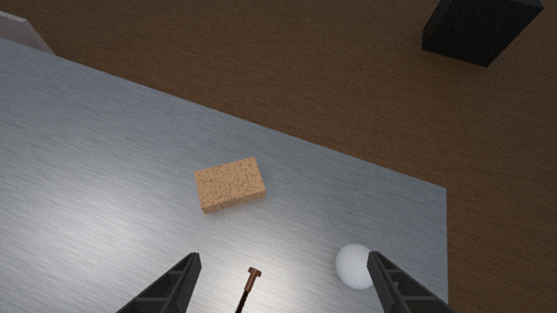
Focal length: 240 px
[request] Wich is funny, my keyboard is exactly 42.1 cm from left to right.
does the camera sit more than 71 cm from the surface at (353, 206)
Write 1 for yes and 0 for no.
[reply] 0
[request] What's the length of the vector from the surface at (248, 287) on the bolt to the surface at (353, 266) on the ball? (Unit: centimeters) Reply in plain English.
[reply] Close to 16.5 cm.
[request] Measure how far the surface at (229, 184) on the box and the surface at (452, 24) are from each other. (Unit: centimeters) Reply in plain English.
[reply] approx 262.3 cm
